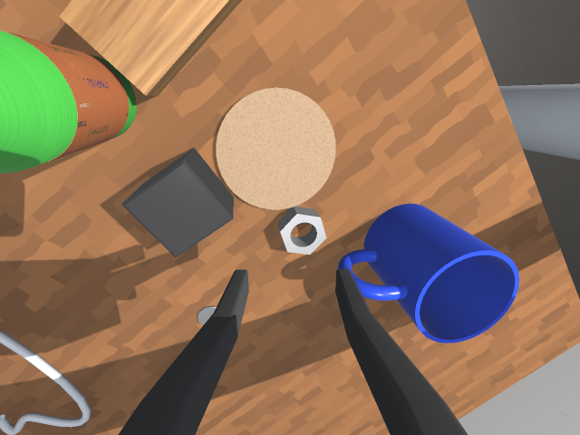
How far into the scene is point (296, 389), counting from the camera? 0.312 m, roughly.
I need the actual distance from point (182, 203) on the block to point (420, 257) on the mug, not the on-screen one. My estimate is 0.151 m.
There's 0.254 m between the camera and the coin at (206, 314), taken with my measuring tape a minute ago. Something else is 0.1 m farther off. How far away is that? Going by the figure you gave, it's 0.354 m.
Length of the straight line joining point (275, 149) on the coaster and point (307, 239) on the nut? It comes to 0.075 m.
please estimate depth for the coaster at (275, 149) Depth: 0.208 m.
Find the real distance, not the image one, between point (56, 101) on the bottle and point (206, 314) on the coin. Straight line: 0.195 m.
